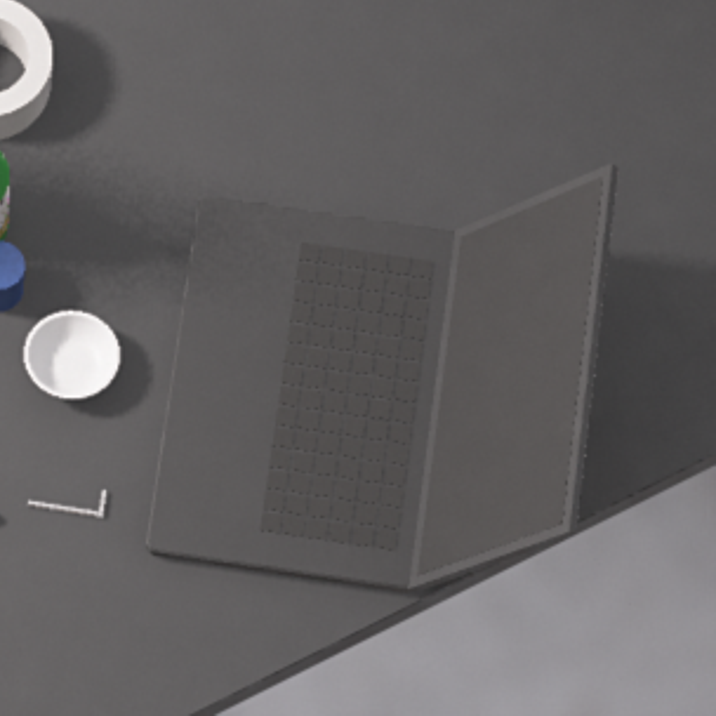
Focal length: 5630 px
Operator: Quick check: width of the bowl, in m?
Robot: approx. 0.08m
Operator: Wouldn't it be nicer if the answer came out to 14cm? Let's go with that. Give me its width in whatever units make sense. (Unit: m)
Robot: approx. 0.08m
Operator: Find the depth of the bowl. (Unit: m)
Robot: approx. 4.67m
